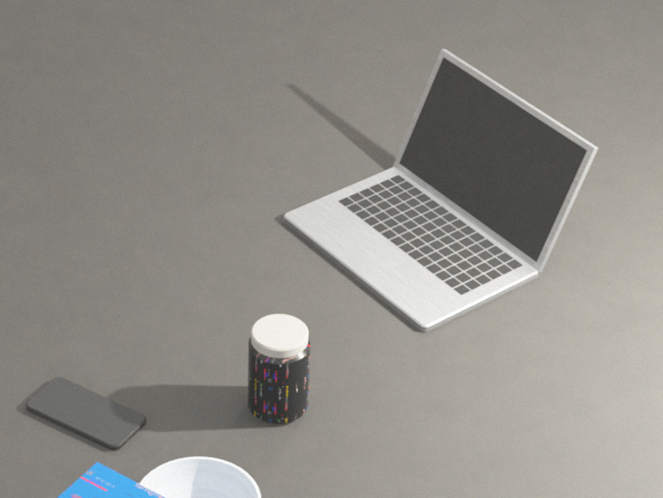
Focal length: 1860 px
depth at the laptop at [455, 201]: 2.6 metres
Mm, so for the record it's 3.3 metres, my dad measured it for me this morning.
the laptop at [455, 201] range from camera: 3.3 metres
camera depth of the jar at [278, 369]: 2.8 metres
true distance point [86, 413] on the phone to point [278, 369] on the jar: 0.3 metres
